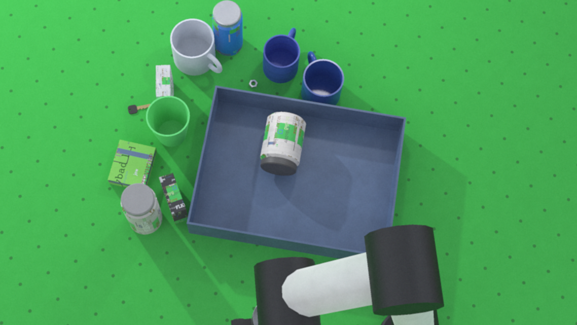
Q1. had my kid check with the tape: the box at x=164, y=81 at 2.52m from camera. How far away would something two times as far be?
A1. 5.04m

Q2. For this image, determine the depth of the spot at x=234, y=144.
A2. 2.59m

